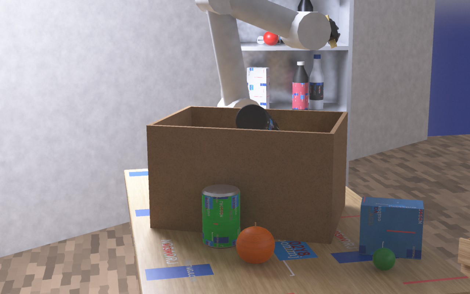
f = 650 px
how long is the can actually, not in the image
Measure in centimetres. 12.3 centimetres.
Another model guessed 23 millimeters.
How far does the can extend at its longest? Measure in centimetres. 12.3 centimetres.
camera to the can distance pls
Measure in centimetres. 123 centimetres.
